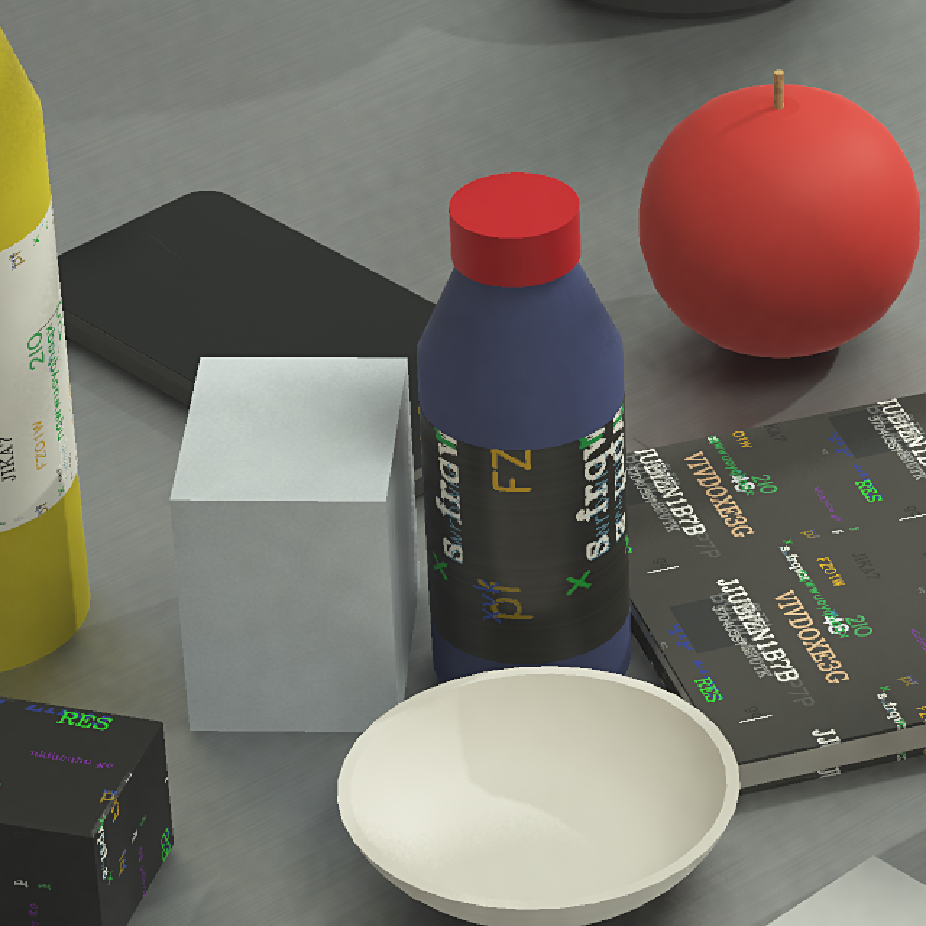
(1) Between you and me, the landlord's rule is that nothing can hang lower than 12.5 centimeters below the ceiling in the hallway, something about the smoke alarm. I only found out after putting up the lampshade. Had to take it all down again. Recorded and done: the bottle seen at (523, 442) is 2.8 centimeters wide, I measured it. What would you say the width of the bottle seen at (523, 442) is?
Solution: 2.8 centimeters
